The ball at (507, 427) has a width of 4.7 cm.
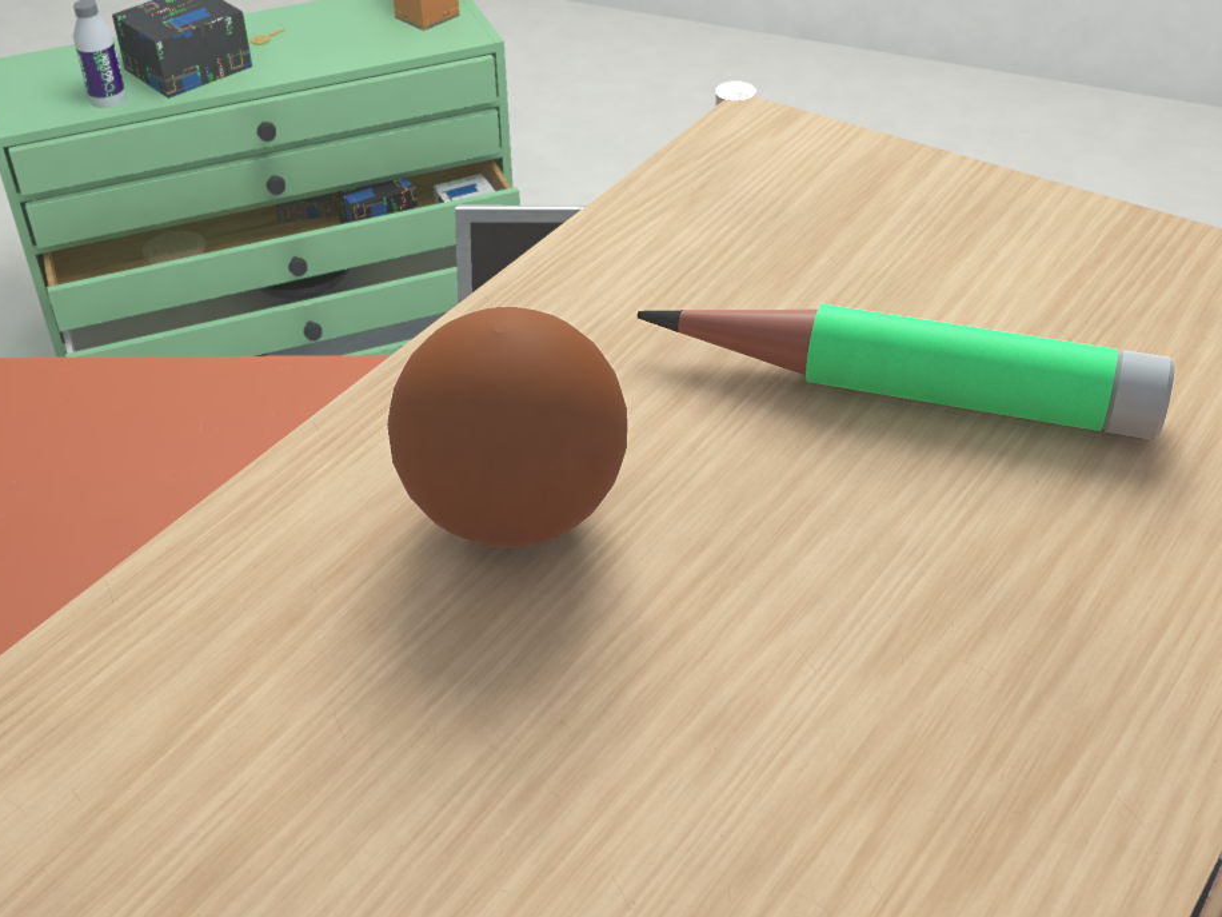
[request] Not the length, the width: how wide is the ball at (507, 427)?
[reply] 4.7 cm.
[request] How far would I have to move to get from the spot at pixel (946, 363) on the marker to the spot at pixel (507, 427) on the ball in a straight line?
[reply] Roughly 11 cm.
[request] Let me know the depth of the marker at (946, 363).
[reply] Roughly 34.3 cm.
